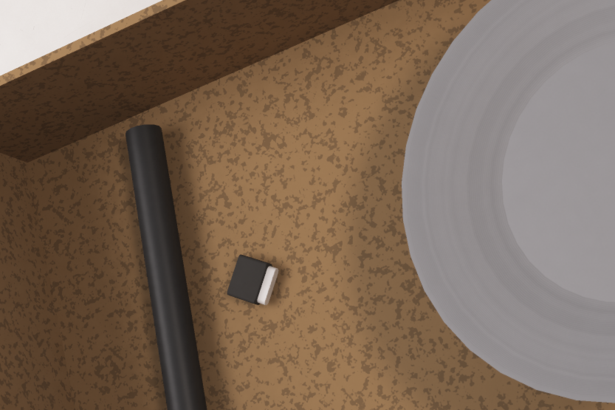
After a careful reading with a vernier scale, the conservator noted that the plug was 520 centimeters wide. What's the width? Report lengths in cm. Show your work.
520 centimeters can't be right, so I'll go by the picture.
Distance from the camera ≈ 85.1 cm
Opposite edges: (232, 274), (272, 287)
Size in pixels = √((272 - 232)² + (287 - 274)²) = 42 px
Focal length ≈ 1320 px
True size = distance from the camera · size in pixels / focal length = 85.1 · 42 / 1320 = 2.7 cm
